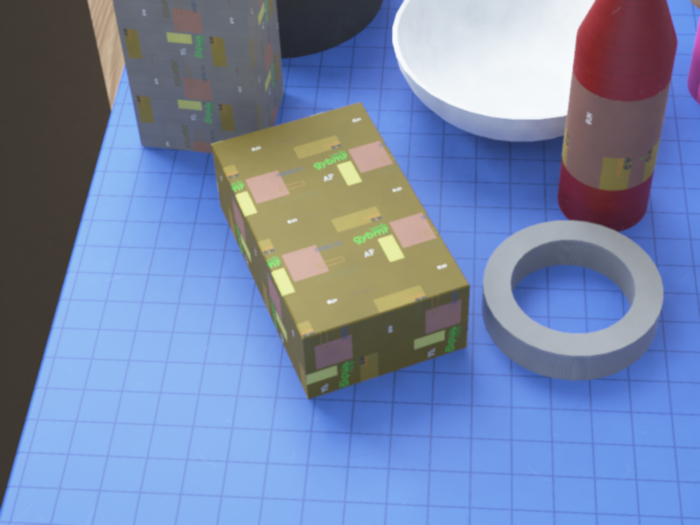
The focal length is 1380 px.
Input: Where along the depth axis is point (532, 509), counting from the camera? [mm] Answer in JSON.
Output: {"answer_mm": 771}
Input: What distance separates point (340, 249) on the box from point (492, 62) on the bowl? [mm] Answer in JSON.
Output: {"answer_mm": 263}
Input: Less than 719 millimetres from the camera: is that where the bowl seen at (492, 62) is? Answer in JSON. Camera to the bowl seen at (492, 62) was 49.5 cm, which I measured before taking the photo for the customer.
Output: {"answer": true}
